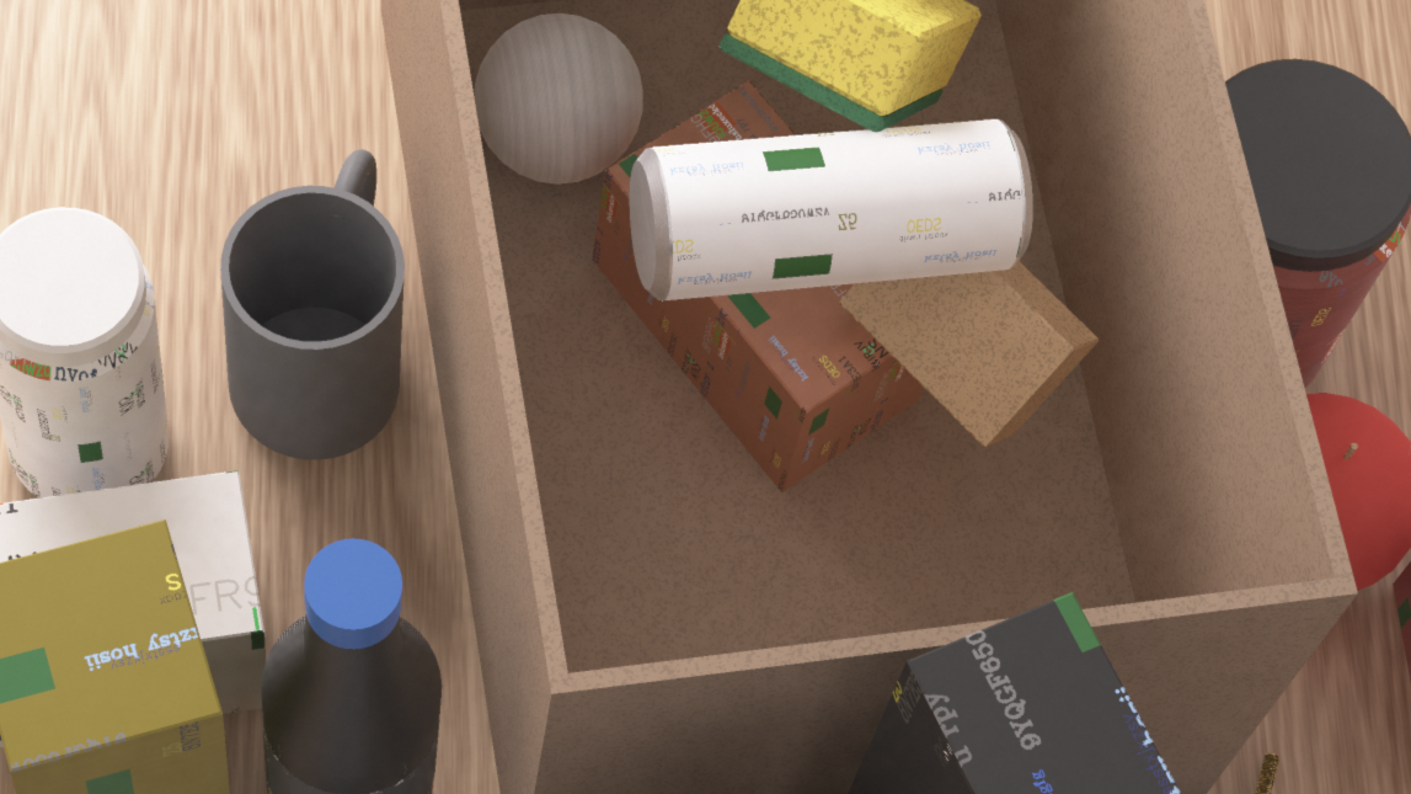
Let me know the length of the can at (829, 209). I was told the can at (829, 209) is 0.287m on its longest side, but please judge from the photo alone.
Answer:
Maybe 0.139m.
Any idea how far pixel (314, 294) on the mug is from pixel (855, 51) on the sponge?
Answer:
Close to 0.26m.
